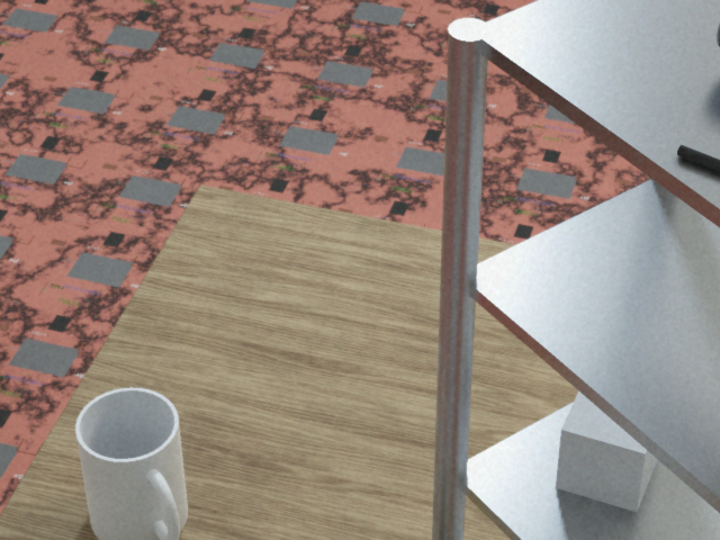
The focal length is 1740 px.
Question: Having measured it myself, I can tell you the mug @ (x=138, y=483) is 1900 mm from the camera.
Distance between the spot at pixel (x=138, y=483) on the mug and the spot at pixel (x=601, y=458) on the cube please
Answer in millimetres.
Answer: Around 666 mm.

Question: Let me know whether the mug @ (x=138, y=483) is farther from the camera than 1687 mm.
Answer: Yes.

